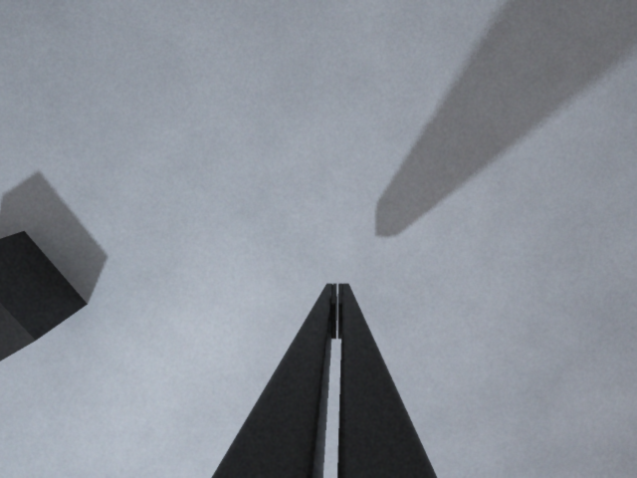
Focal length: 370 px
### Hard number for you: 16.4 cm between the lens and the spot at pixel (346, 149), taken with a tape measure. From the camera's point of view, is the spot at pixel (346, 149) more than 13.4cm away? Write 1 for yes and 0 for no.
1

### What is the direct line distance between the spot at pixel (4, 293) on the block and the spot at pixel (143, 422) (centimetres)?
10.4cm

